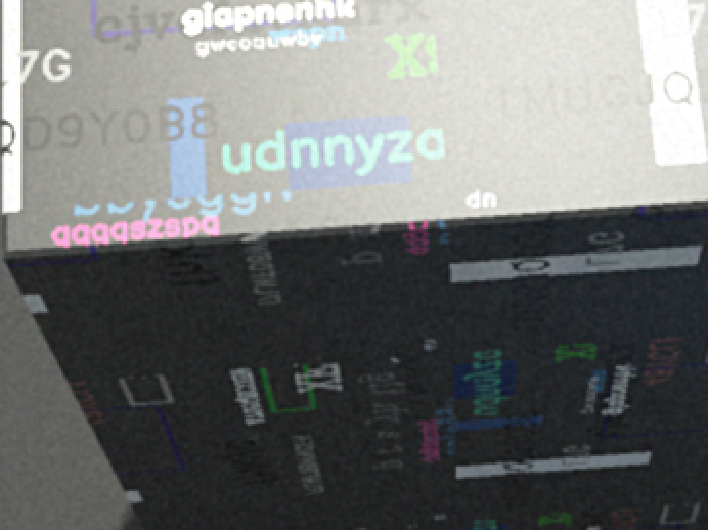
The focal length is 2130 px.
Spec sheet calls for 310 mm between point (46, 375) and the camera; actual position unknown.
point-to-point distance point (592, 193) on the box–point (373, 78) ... 35 mm
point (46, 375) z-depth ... 512 mm
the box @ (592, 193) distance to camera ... 289 mm
